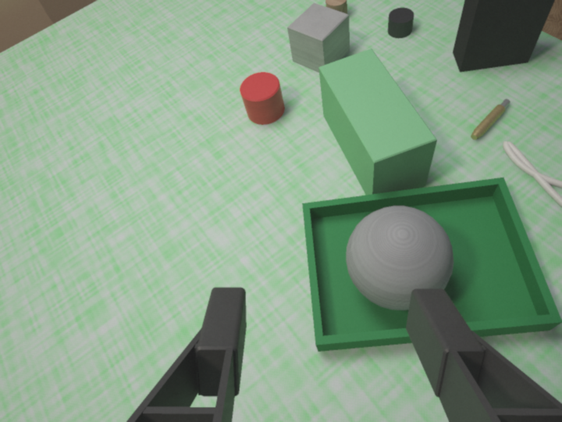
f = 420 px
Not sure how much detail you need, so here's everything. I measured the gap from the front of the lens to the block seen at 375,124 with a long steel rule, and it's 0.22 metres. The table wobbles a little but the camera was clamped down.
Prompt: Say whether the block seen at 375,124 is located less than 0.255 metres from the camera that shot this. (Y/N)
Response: Y

